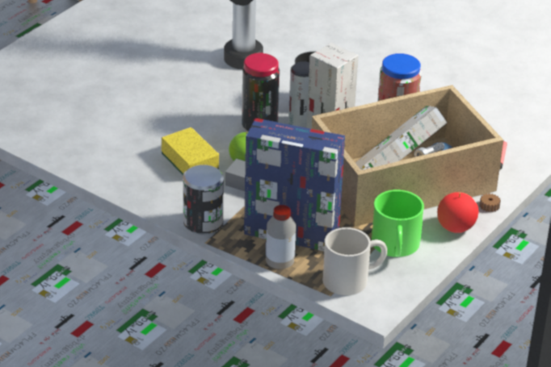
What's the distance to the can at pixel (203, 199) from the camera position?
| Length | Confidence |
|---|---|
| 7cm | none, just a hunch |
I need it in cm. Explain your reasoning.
True span ≈ 12.7 cm
Edge pixels: (203, 164), (203, 234)
Span in the image = 234 - 164 = 70 px
Focal length ≈ 1620 px
Depth = focal length * true span / span in the image = 1620 * 12.7 / 70 = 293.9 cm
